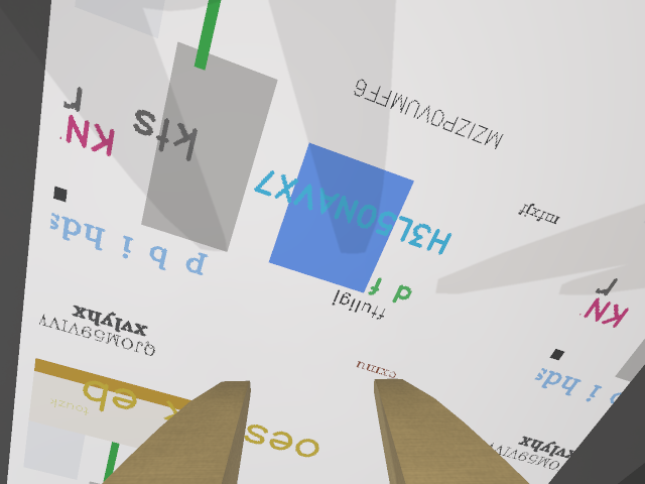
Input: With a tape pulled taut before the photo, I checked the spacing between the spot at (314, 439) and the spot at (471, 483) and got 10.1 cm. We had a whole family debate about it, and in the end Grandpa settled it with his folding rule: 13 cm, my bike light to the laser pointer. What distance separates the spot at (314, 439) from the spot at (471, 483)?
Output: 10.1 cm
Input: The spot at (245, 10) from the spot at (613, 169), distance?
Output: around 13.1 cm
